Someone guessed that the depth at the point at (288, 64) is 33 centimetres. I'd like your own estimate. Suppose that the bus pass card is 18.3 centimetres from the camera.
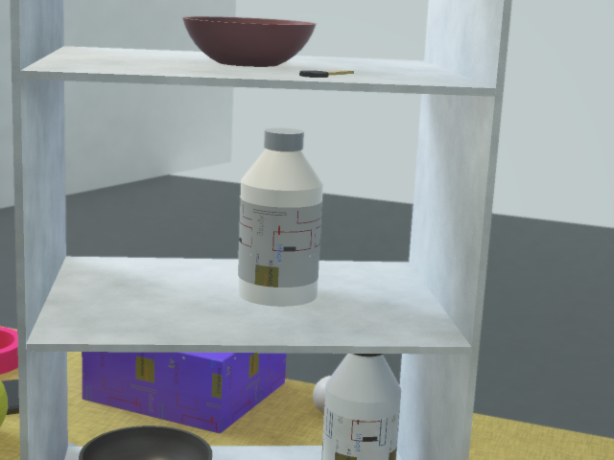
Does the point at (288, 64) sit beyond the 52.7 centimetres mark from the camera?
Yes

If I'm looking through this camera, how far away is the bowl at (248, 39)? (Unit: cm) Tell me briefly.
69.5 centimetres from the camera.

